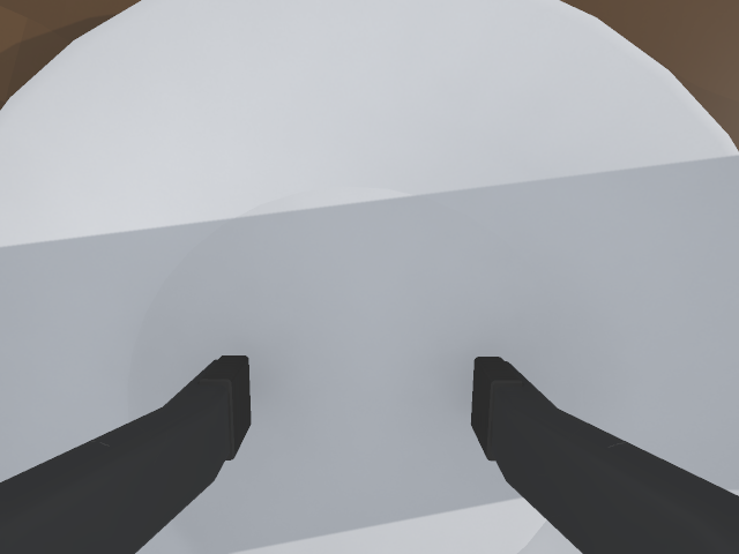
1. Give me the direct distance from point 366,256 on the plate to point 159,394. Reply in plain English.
My estimate is 0.08 m.
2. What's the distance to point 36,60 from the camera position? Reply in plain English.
Roughly 0.13 m.
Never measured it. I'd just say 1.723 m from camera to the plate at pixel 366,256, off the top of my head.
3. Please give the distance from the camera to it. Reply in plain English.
Around 0.134 m.
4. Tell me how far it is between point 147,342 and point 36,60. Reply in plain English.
It's about 0.089 m.
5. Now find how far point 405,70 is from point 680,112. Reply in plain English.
Straight line: 0.069 m.
